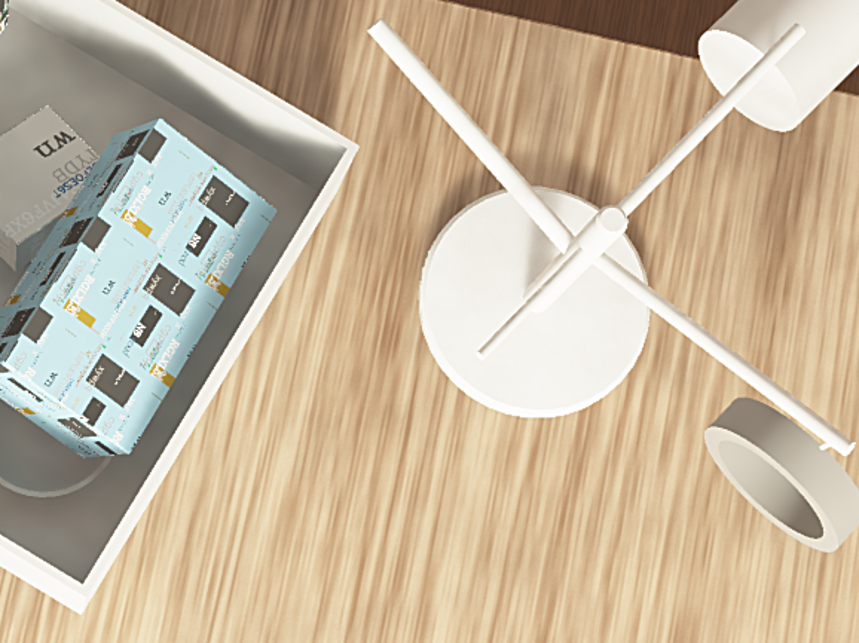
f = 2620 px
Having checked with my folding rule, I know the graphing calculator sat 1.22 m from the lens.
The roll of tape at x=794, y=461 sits 1.42 m from the camera.
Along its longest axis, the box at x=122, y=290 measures 0.18 m.
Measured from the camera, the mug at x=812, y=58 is 1.52 m away.
